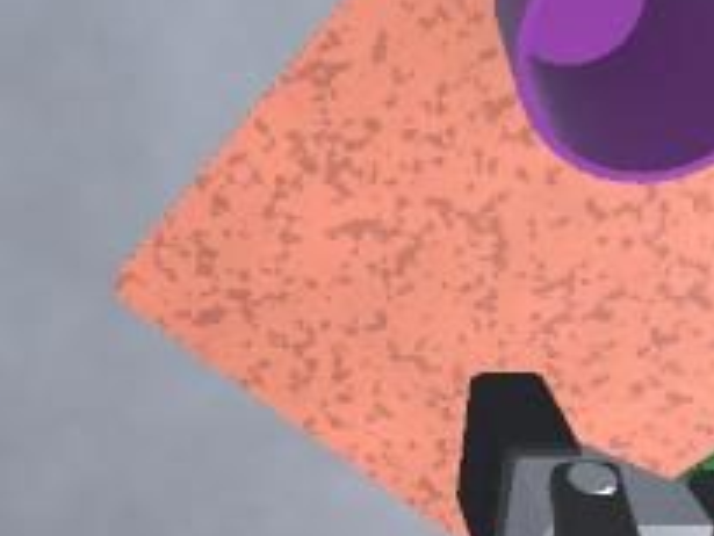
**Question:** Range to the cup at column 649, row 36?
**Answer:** Approximately 13.7 inches

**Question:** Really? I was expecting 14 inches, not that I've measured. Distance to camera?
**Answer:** Approximately 13.7 inches

